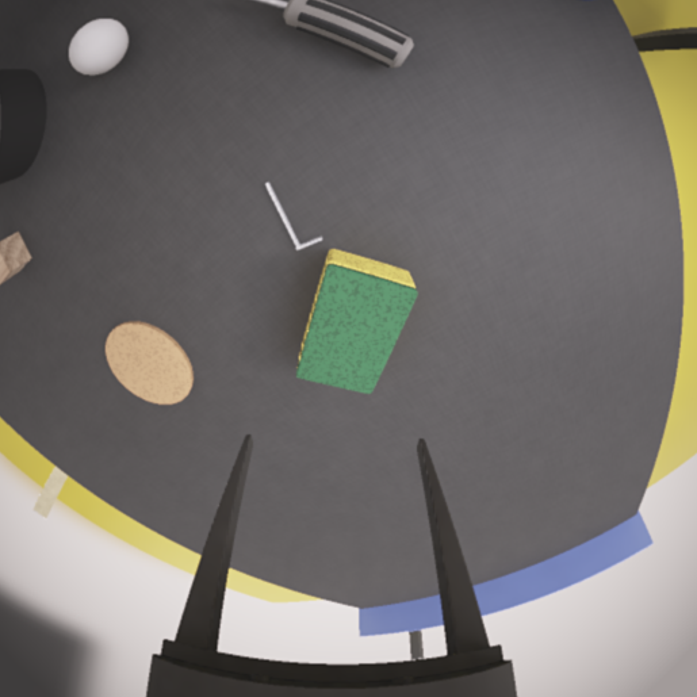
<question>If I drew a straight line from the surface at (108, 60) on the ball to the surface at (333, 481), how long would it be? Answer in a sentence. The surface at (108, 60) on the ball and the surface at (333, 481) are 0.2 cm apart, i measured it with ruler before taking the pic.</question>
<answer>That 0.2 cm doesn't fit this picture. I'd estimate 43.7 cm.</answer>
